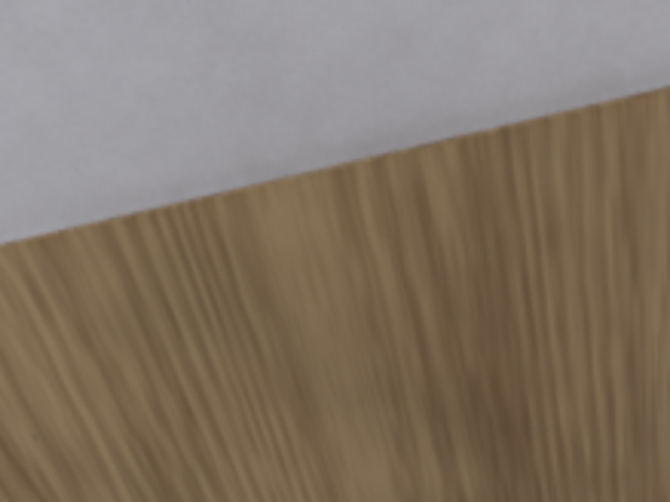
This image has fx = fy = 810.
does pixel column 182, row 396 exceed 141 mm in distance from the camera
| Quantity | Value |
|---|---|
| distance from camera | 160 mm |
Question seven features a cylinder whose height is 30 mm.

Yep

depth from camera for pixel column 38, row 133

Roughly 134 mm

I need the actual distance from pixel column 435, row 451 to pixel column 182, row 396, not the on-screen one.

Roughly 55 mm

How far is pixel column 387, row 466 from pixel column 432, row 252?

Roughly 53 mm

